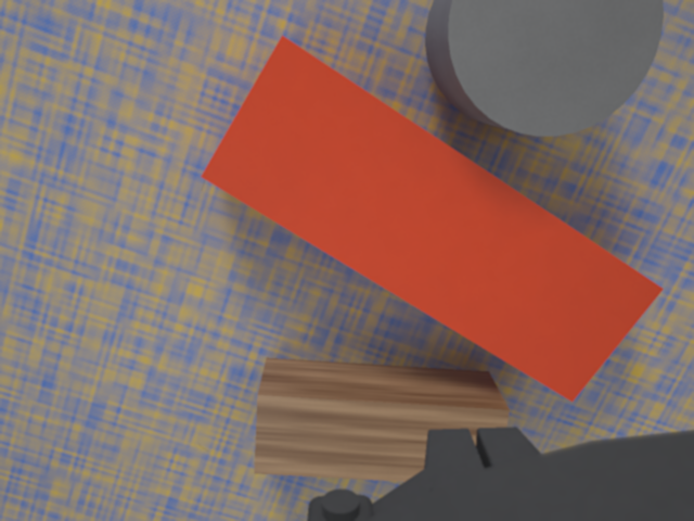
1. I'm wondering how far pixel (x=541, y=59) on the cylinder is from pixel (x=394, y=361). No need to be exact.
11 centimeters
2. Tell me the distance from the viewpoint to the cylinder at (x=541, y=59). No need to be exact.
16 centimeters
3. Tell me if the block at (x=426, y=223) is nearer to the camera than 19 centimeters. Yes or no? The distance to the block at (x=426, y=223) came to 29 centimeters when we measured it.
no
